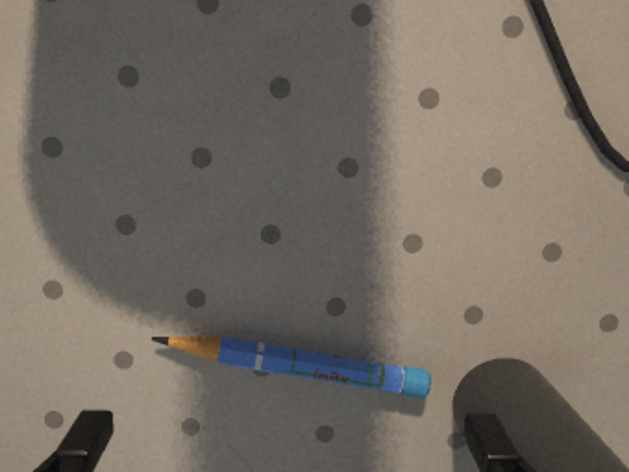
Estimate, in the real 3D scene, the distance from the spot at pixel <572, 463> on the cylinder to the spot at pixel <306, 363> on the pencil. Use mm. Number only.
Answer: 83
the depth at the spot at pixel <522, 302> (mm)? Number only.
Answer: 218
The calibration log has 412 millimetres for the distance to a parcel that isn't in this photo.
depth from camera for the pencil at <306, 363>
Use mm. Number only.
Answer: 210
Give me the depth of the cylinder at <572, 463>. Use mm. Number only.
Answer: 162
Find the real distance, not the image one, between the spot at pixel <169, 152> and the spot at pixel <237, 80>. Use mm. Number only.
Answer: 31
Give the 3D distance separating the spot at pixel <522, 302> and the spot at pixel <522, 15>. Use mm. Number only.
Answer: 92
